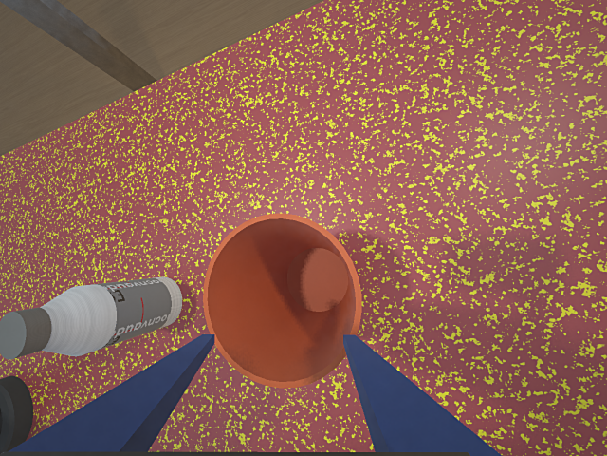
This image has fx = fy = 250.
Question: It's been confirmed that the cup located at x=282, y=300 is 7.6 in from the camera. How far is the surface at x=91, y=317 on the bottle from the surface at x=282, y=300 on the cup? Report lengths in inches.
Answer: 5.1 in.

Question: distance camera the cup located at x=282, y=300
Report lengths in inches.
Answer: 7.6 in.

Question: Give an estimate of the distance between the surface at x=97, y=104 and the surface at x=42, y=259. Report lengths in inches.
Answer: 69.7 in.

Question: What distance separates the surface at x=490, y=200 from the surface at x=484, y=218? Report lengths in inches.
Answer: 0.5 in.

